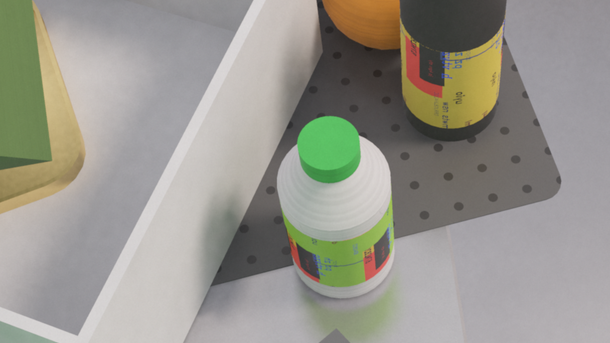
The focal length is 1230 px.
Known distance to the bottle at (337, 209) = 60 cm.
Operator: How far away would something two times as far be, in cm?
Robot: 120 cm
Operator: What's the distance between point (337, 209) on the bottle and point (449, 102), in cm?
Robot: 11.9 cm
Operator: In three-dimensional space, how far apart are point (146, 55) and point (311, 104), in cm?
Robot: 11 cm
